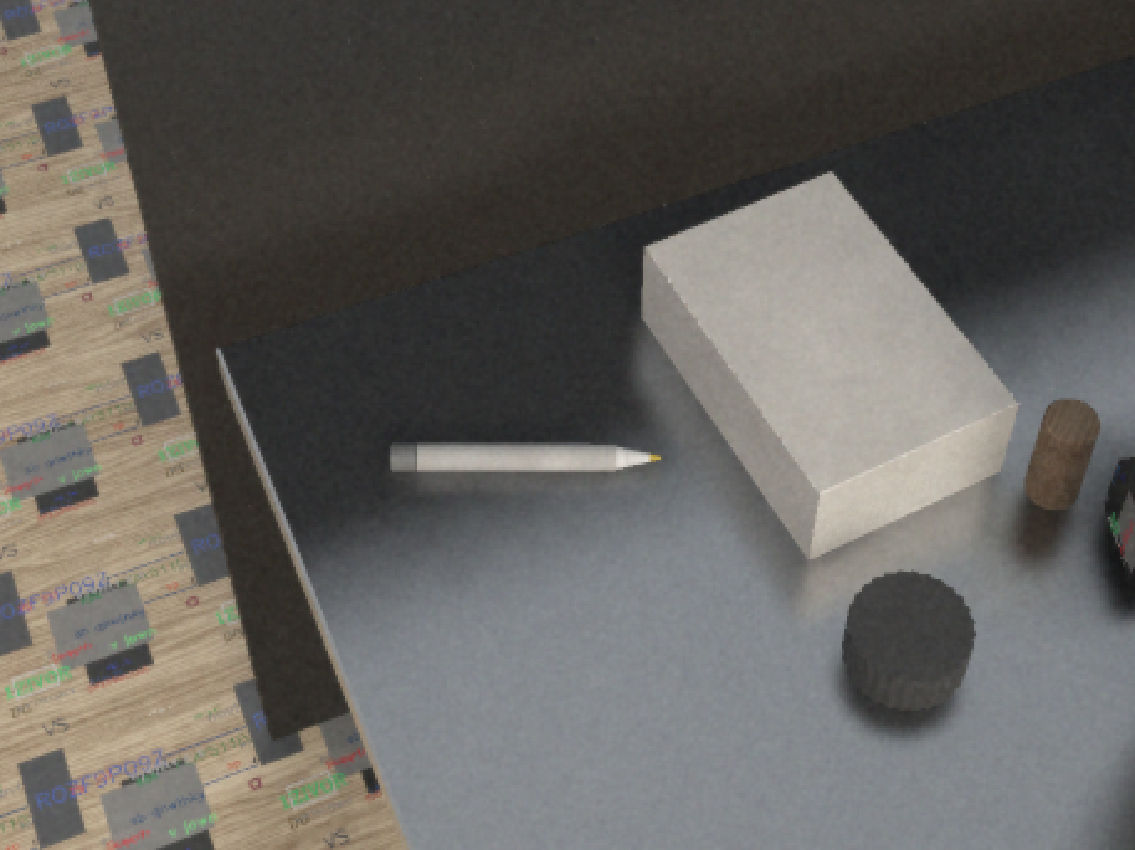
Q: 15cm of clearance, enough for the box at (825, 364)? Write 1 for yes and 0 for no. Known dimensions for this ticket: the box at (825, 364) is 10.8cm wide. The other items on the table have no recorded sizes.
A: 1
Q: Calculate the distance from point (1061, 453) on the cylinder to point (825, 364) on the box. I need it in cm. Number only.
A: 10.4
